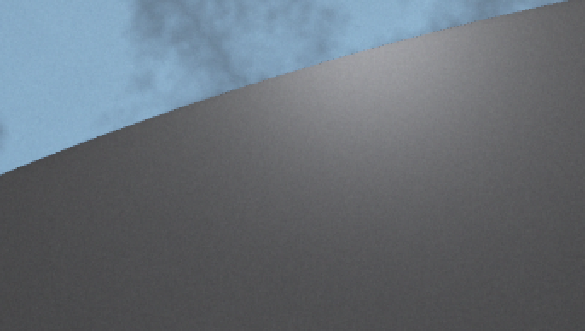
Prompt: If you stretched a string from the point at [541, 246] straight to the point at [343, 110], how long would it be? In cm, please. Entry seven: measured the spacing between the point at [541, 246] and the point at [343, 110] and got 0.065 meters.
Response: 6.5

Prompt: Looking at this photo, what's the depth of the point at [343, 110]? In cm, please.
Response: 16.8

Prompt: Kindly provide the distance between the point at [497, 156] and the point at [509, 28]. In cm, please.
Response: 3.4

